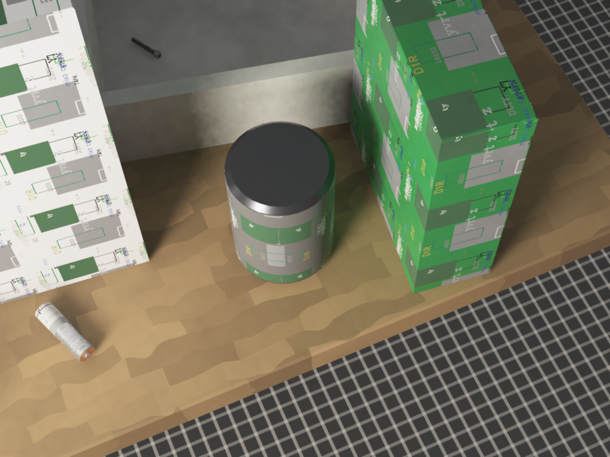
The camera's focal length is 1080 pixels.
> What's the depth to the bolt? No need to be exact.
roughly 89 cm
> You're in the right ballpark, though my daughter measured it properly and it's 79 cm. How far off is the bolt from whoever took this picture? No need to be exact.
79 cm
